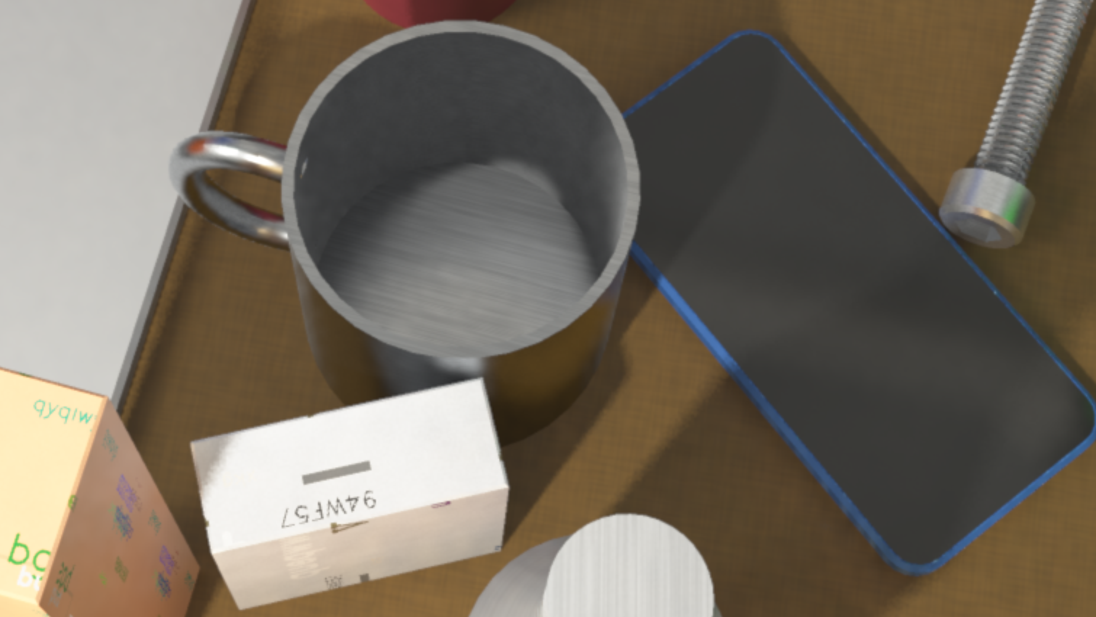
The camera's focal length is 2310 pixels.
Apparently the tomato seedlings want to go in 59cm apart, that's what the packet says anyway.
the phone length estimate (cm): 16
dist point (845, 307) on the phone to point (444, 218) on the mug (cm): 12
